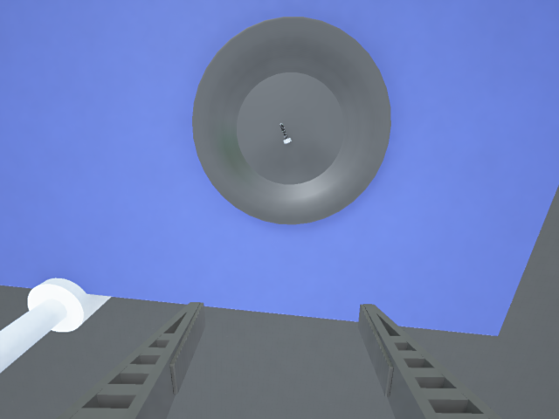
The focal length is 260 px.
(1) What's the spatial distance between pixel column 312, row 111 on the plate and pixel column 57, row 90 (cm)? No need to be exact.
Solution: Approx. 33 cm
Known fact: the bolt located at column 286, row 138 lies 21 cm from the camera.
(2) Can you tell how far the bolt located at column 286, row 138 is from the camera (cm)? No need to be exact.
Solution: 21 cm
